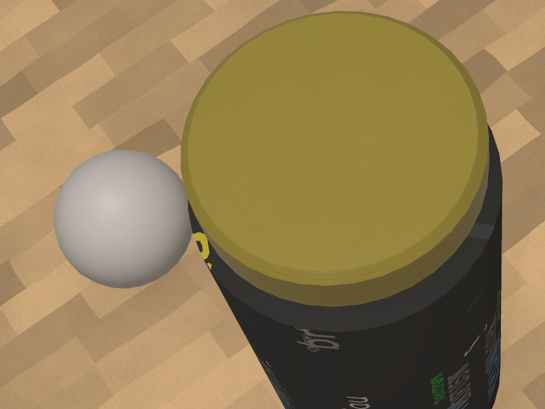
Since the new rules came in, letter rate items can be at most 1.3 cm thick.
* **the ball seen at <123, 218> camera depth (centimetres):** 36.1
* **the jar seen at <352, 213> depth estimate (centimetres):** 23
